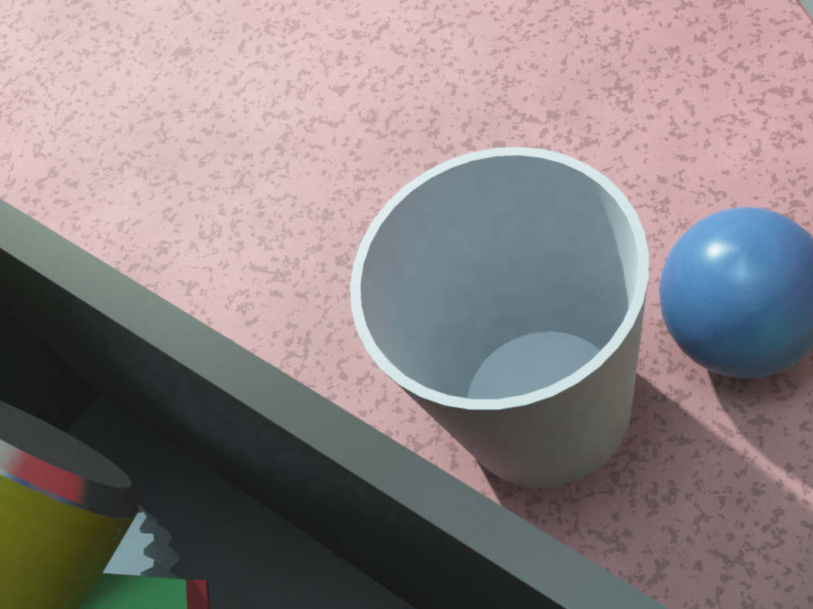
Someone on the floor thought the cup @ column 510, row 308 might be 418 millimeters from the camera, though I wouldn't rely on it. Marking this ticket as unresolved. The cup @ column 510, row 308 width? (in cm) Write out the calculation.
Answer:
Depth ≈ 38.5 cm
Edge pixels: (403, 187), (632, 404)
Span in pixels = √((632 − 403)² + (404 − 187)²) = 315 px
Focal length ≈ 1250 px
True span = depth × span in pixels ÷ focal length = 38.5 × 315 ÷ 1250 = 9.7 cm
